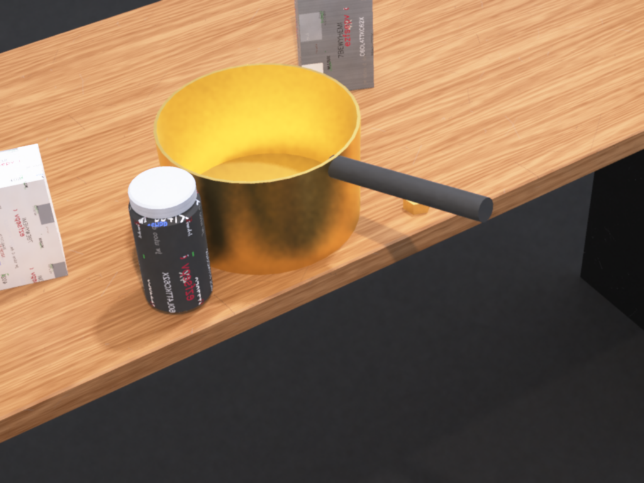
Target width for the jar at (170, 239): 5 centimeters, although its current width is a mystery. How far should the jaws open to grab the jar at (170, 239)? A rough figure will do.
~6 centimeters
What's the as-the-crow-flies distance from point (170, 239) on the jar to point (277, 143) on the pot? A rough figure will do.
~27 centimeters
